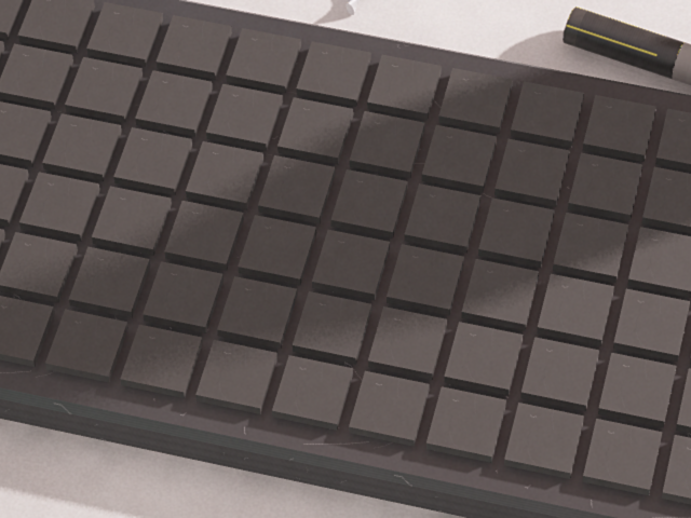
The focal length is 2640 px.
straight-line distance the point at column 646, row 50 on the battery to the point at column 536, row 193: 61 mm.
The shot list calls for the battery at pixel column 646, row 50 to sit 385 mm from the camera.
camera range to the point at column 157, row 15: 701 mm.
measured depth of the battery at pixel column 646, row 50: 701 mm.
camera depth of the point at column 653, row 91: 688 mm.
